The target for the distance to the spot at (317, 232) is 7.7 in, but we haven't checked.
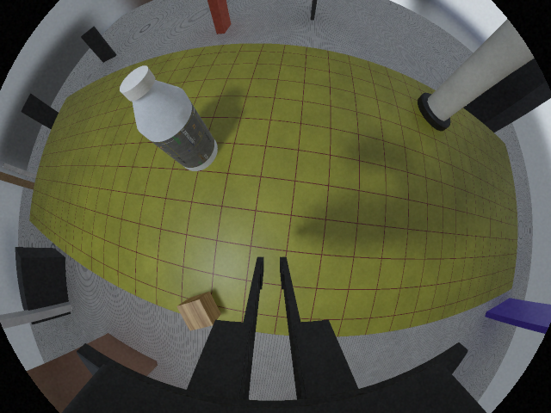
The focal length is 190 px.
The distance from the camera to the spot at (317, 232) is 9.2 in.
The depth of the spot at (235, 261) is 9 in.
